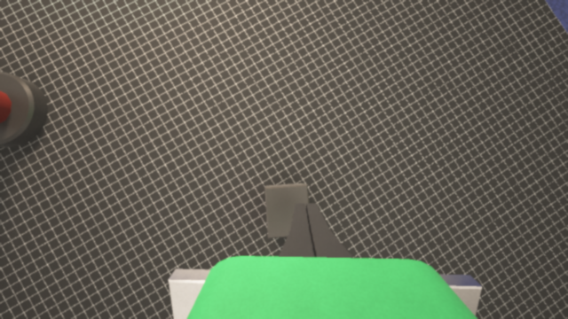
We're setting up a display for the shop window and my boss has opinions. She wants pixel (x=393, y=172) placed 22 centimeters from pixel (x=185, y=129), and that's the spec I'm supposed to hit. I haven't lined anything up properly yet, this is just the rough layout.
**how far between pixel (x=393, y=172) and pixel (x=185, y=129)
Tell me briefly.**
I get 28 centimeters.

